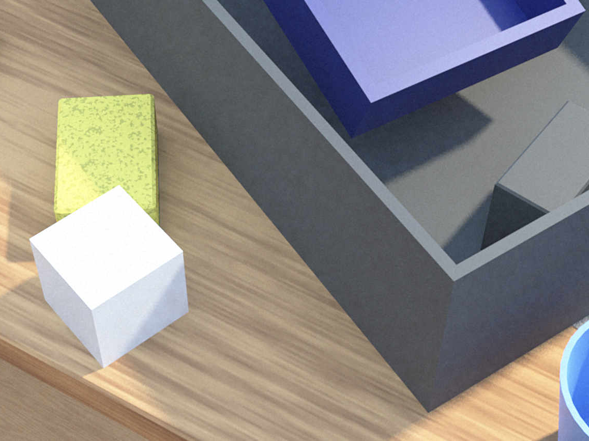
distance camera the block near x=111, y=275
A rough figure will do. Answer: 0.64 m
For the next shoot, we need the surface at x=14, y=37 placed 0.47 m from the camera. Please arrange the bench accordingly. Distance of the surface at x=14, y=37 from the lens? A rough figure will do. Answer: 0.82 m
